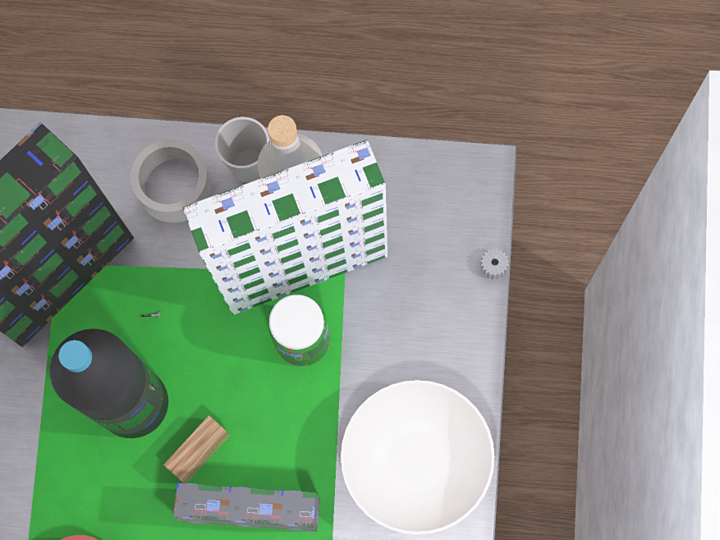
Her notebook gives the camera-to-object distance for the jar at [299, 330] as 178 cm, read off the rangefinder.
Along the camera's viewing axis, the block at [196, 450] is 183 cm out.
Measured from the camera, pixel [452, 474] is 185 cm away.
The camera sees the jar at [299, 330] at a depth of 178 cm.
